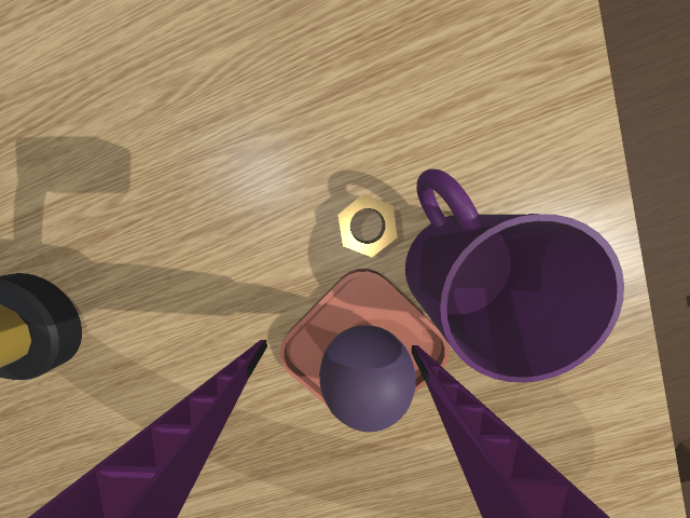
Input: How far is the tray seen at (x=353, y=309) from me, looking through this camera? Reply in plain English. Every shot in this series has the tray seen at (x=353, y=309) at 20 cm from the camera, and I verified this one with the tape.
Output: 20 cm, as you mentioned.
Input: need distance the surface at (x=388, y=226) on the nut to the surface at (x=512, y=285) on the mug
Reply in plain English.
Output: Straight line: 10.7 cm.
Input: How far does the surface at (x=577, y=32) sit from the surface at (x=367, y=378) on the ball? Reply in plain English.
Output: Straight line: 26.6 cm.
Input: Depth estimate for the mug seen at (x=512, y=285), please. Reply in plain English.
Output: Depth: 18.2 cm.
